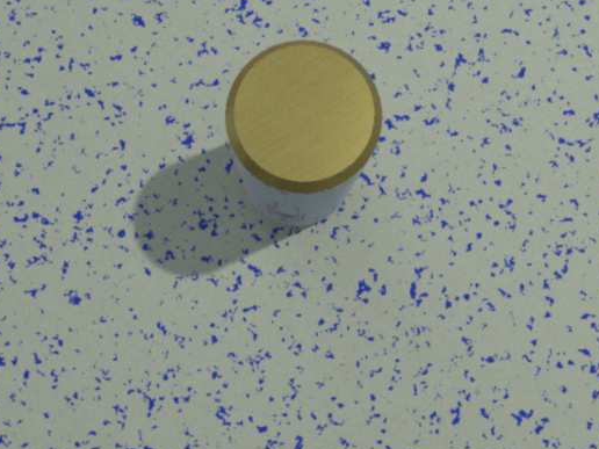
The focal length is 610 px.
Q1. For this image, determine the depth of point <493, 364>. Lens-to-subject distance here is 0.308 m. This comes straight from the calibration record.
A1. 0.308 m

